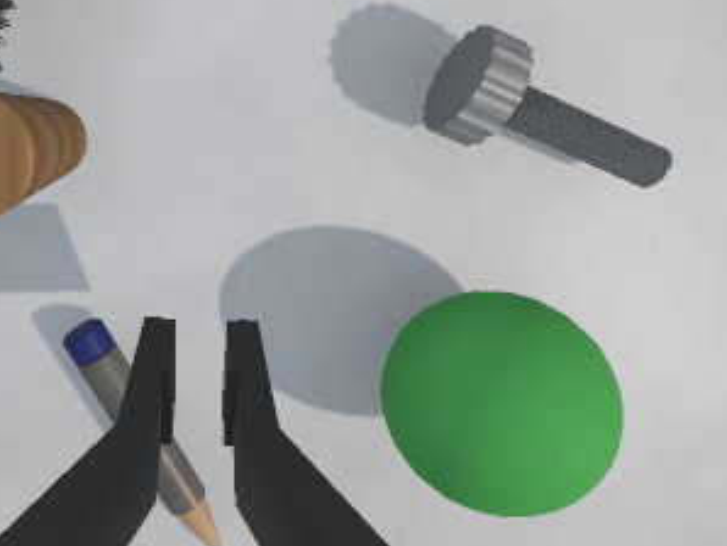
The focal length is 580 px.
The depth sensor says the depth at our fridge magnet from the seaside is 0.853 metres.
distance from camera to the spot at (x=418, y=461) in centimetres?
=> approx. 15.6 cm
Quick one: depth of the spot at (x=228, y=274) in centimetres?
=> approx. 16.6 cm
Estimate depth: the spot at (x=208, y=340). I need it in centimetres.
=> approx. 16.9 cm
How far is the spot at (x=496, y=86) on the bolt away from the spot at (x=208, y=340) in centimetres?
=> approx. 10.2 cm
